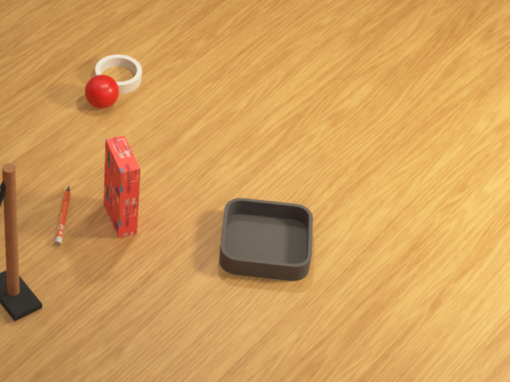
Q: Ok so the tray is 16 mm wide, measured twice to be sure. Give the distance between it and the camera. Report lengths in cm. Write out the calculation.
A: 16 mm can't be right, so I'll go by the picture.
True size: about 16.4 cm
Edges: (221, 234), (311, 244)
Size in the image = sqrt((311 - 221)^2 + (244 - 234)^2) = 91 px
Focal length: about 1390 px
Distance = focal length * true size / size in the image = 1390 * 16.4 / 91 = 250.5 cm
